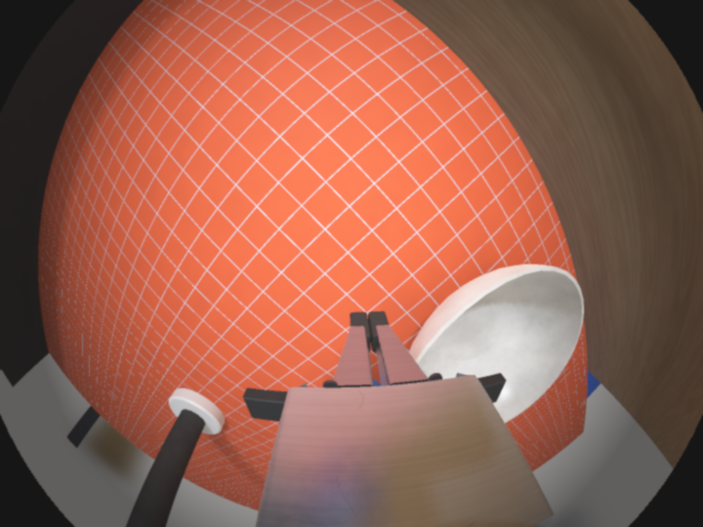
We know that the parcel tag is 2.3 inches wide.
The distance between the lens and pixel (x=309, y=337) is 8.6 inches.
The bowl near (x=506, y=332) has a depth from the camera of 8.8 inches.
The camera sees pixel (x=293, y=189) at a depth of 6.9 inches.
